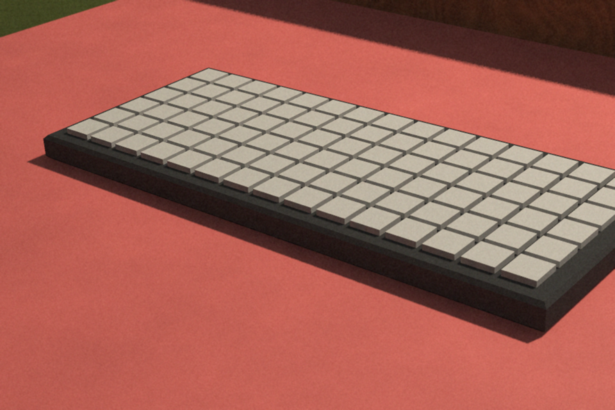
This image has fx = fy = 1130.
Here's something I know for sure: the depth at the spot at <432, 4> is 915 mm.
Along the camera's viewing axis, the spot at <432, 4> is 915 mm out.
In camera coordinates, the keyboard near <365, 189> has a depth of 601 mm.
